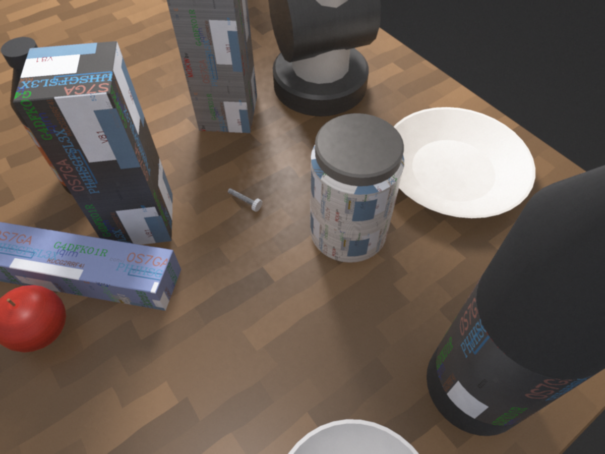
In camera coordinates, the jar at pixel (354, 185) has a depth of 15.8 inches.
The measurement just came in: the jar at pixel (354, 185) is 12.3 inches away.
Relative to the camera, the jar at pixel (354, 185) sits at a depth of 12.3 inches.
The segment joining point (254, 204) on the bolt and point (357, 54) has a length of 8.4 inches.
